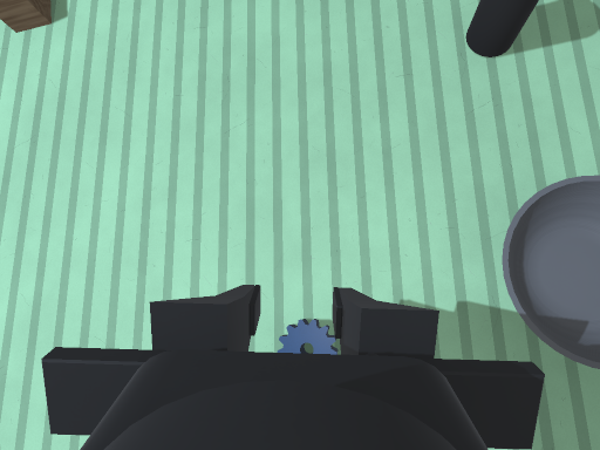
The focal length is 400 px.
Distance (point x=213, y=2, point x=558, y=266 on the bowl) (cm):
29.2
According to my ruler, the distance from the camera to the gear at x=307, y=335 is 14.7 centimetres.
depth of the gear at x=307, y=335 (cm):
14.7
